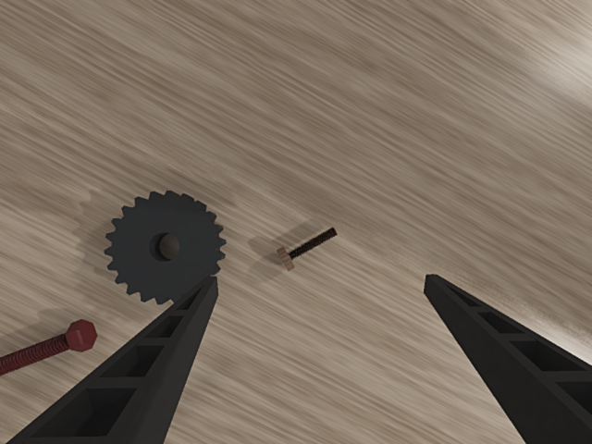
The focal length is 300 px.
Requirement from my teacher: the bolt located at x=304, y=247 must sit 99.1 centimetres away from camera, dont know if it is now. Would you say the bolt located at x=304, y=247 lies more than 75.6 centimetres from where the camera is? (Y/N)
N
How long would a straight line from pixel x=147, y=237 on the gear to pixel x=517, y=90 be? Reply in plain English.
Pixel x=147, y=237 on the gear and pixel x=517, y=90 are 21.3 centimetres apart.
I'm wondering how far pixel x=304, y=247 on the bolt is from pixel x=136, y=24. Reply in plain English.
Going straight from pixel x=304, y=247 on the bolt to pixel x=136, y=24 covers 14.3 centimetres.
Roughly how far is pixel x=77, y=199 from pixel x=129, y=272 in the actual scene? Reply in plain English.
The straight-line distance between pixel x=77, y=199 and pixel x=129, y=272 is 4.8 centimetres.
